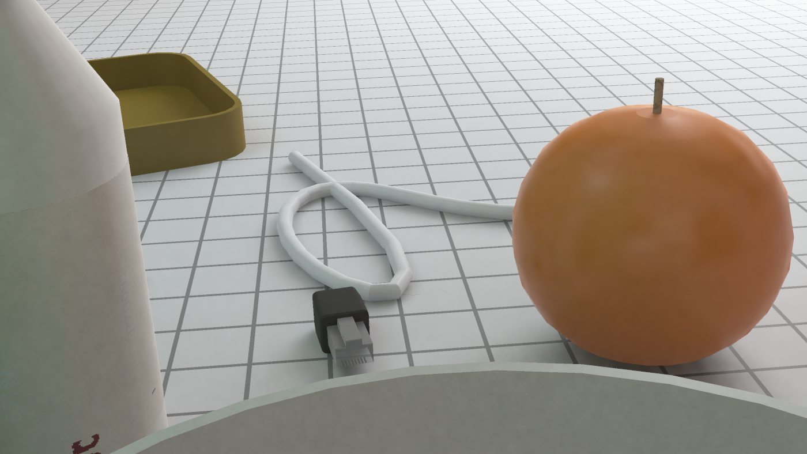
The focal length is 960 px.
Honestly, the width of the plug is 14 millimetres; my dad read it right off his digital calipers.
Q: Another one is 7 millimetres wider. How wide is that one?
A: It works out to 21 millimetres.
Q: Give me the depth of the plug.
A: The distance between the lens and the plug is 246 millimetres.
